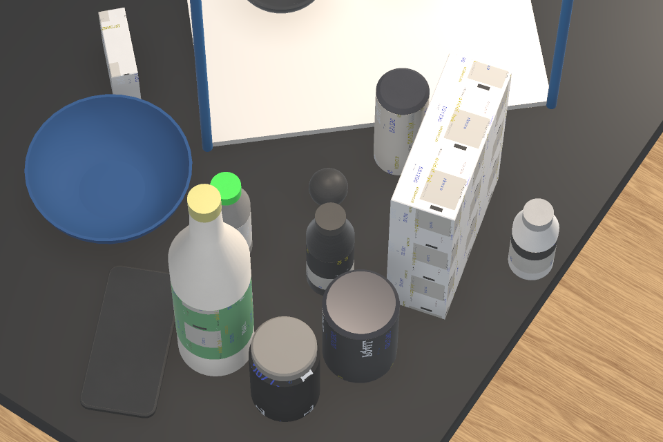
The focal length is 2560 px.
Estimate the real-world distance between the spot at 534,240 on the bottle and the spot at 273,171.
29 centimetres

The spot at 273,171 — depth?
262 centimetres

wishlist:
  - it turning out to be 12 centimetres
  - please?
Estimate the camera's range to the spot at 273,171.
262 centimetres

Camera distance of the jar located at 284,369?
240 centimetres

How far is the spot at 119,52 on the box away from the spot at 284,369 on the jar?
41 centimetres

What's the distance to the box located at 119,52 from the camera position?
261 centimetres

